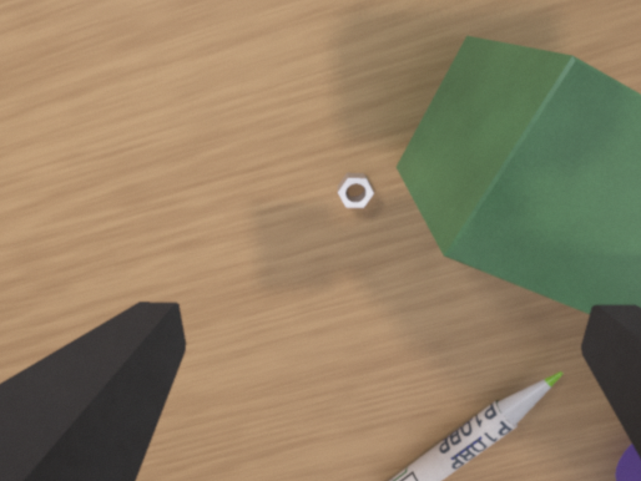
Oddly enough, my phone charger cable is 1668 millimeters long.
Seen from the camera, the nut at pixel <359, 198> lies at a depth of 189 millimeters.
